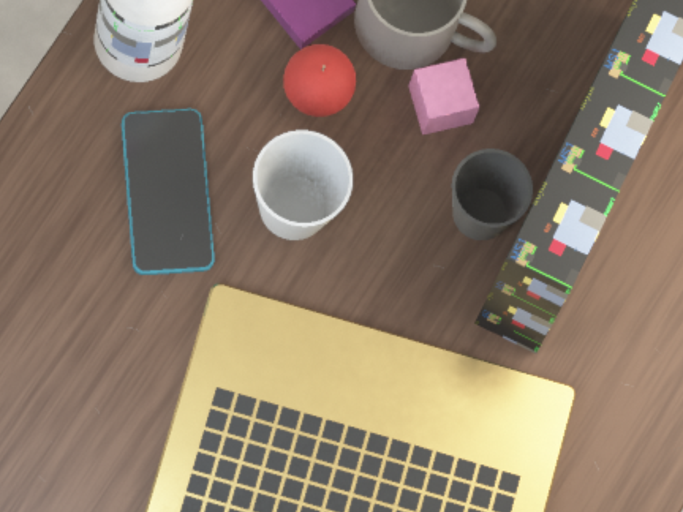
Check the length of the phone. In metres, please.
0.14
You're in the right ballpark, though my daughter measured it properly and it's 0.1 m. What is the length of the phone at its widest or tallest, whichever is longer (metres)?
0.1
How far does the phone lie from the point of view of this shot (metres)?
2.86
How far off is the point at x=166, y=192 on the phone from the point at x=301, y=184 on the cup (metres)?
0.08
